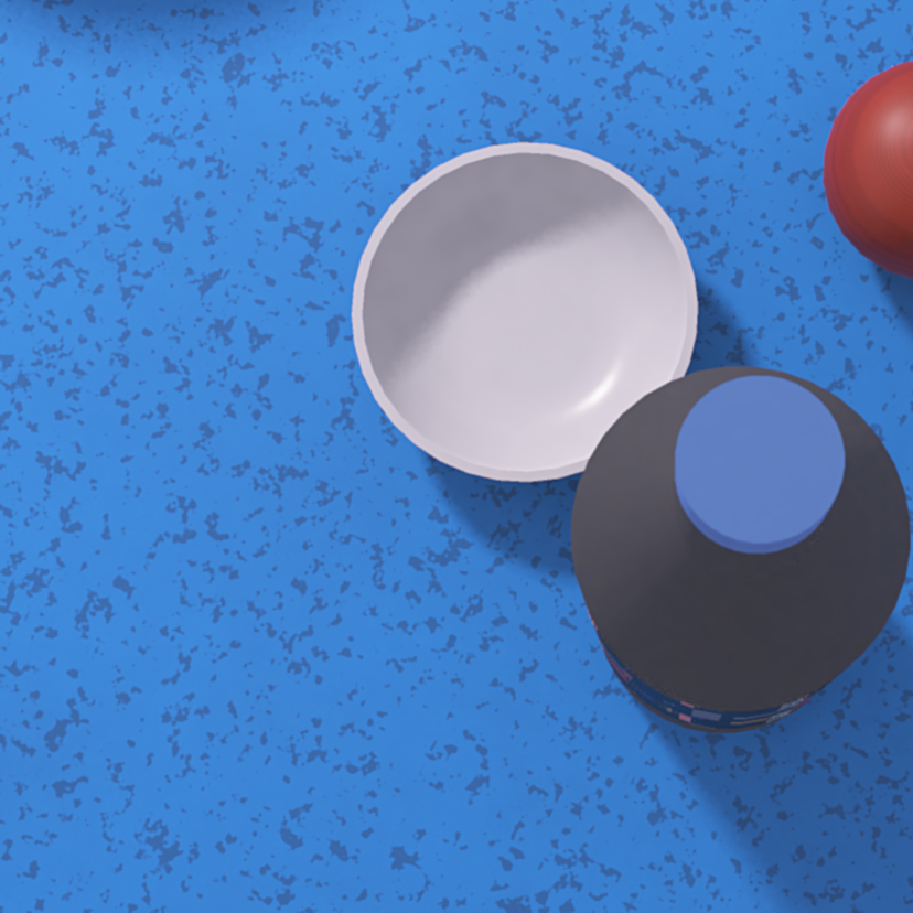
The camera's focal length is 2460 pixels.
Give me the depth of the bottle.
44 cm

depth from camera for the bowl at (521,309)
74.3 cm

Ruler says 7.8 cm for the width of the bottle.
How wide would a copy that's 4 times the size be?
31.2 cm

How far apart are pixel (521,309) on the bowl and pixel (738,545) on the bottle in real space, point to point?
31.1 cm

